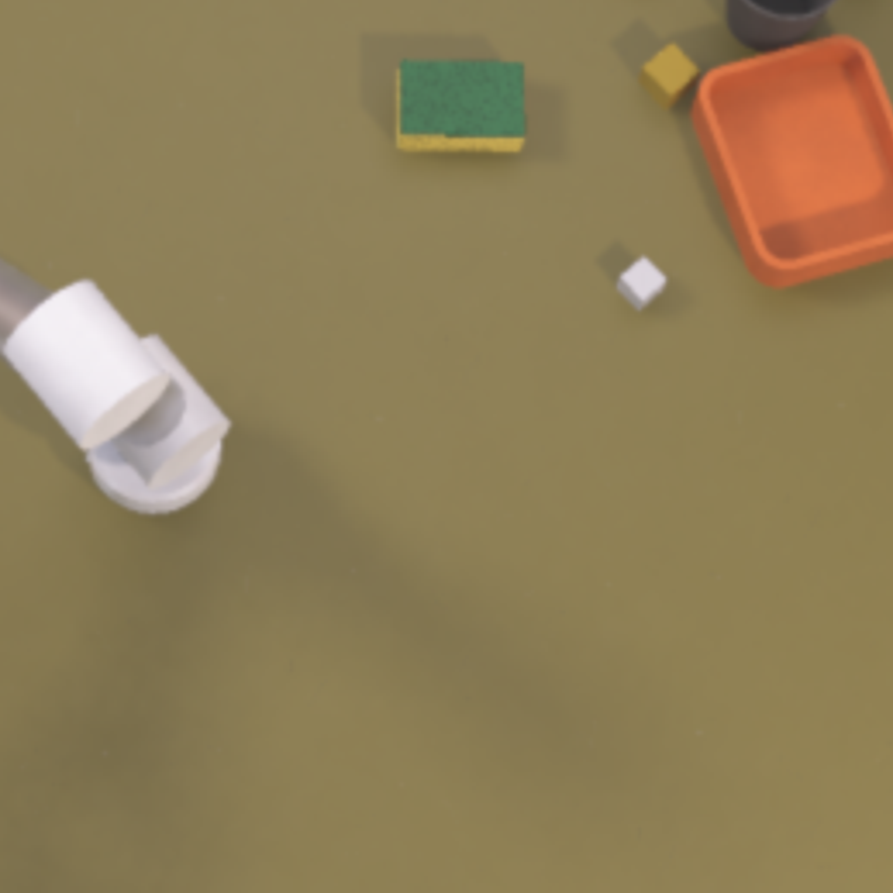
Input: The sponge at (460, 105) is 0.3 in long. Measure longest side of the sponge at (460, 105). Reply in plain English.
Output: Roughly 0.3 feet. The 0.3 in figure must have the wrong number or unit.
